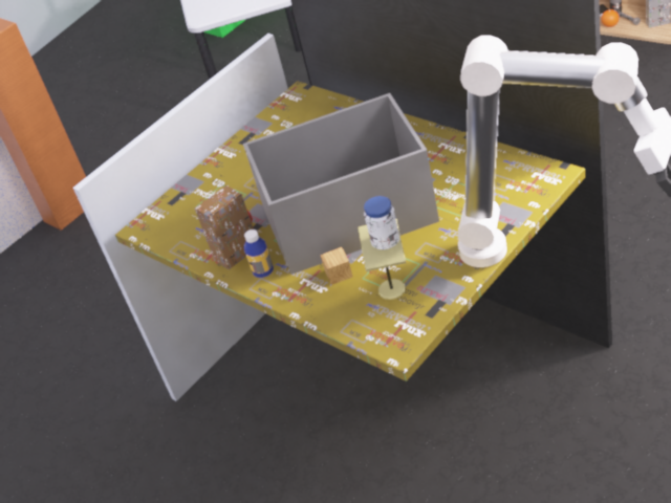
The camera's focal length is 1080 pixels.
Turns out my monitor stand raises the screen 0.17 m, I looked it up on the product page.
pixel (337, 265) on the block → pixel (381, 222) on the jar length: 0.2 m
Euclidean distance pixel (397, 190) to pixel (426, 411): 0.9 m
